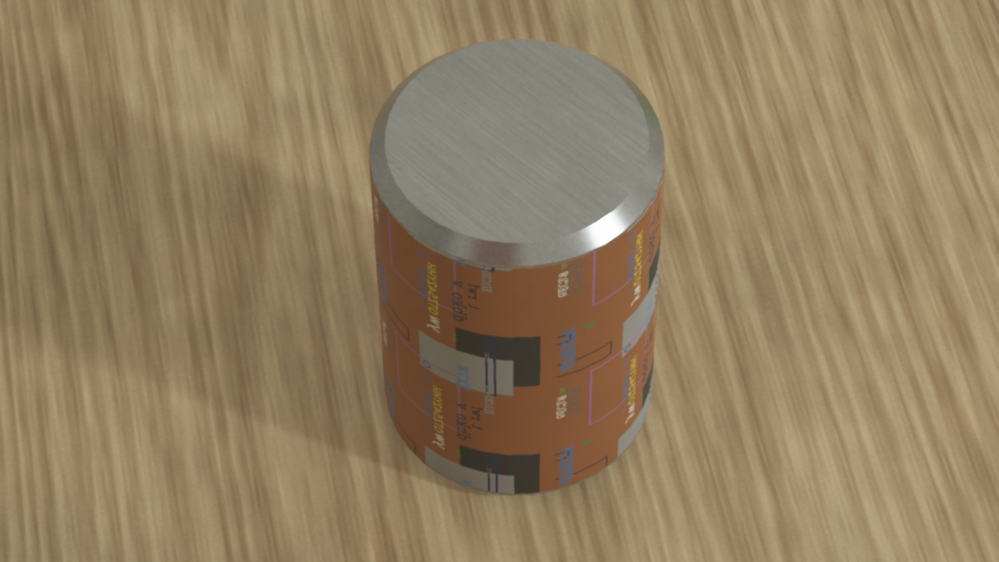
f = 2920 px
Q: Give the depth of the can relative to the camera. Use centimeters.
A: 70.9 centimetres
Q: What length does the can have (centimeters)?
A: 12.6 centimetres
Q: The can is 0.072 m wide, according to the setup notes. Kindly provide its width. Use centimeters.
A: 7.2 centimetres
